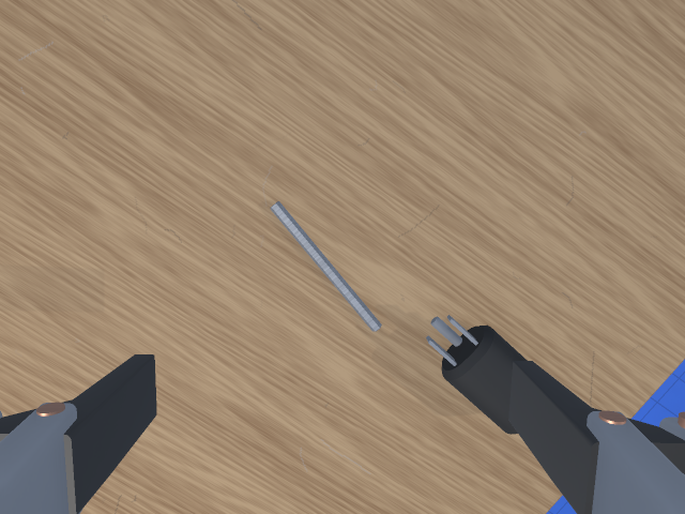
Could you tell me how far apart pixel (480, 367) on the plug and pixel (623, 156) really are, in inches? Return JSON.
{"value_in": 4.3}
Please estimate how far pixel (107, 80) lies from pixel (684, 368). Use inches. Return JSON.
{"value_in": 40.9}
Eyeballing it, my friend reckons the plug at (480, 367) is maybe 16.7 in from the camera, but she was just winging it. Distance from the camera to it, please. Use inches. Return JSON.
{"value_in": 8.1}
